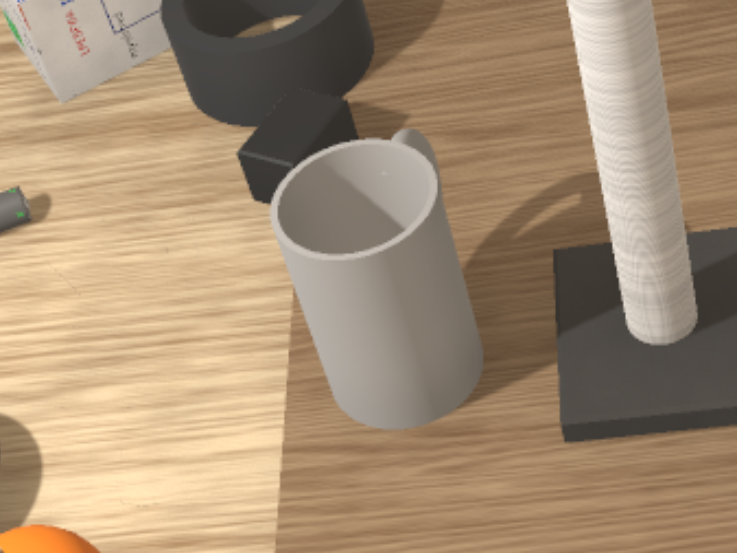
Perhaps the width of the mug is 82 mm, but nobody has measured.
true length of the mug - 118 mm
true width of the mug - 64 mm
